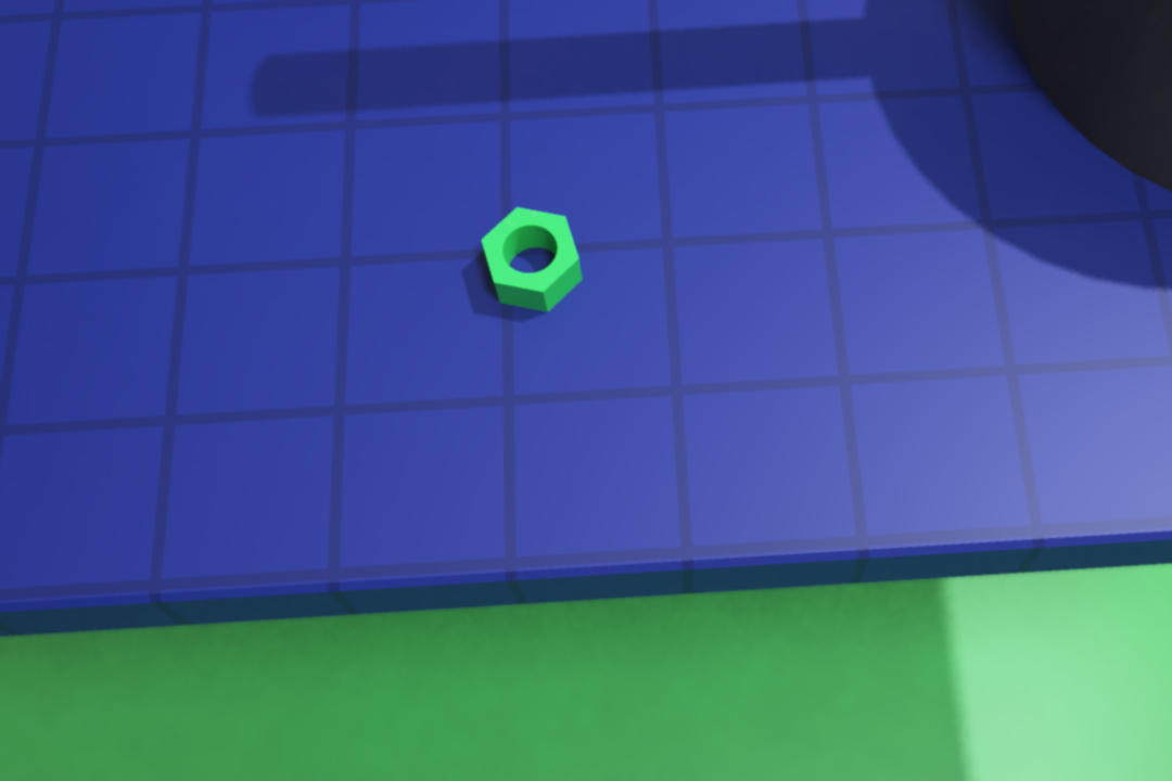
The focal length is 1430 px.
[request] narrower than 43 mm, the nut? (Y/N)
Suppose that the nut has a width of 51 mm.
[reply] N.
